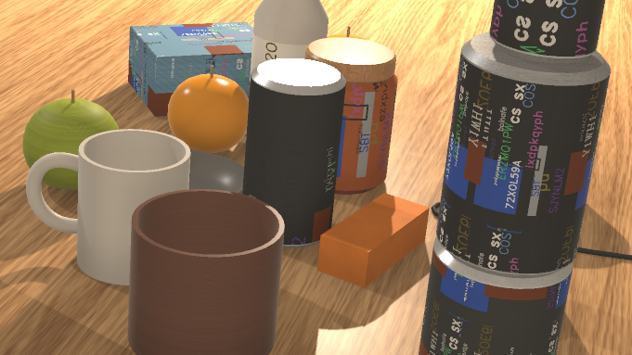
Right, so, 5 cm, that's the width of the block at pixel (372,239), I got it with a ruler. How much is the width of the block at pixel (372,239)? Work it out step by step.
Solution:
Physical size = 5.0 cm (your figure)
So the width is 5.0 cm.
